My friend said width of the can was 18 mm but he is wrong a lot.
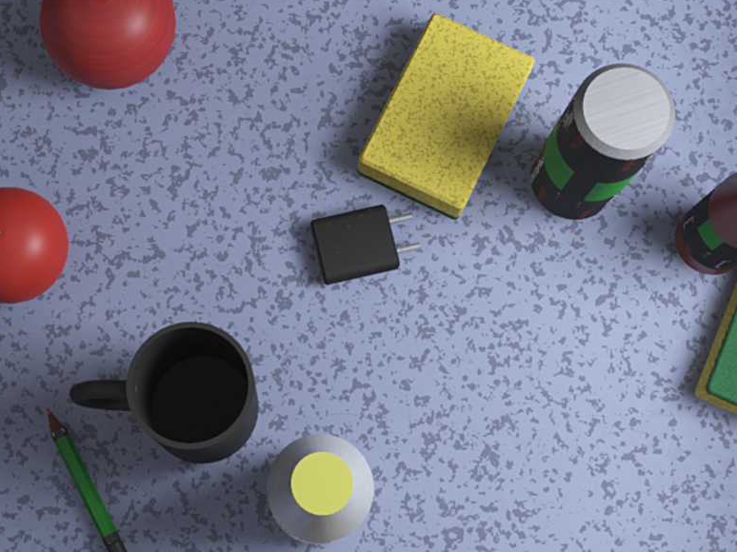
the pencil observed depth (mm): 760
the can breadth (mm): 52
